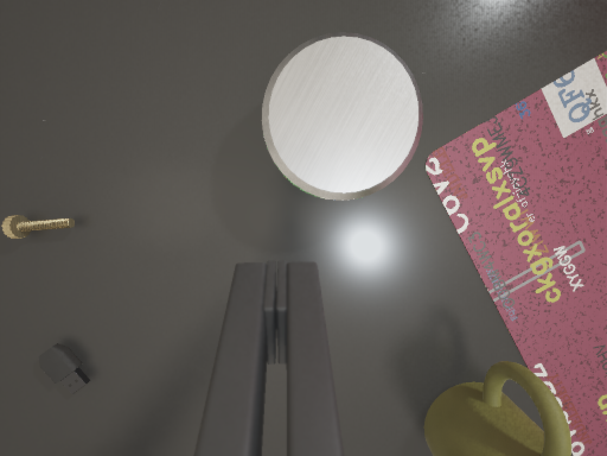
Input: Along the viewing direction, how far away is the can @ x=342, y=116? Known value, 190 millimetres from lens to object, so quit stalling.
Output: 190 millimetres
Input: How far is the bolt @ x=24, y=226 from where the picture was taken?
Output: 225 millimetres
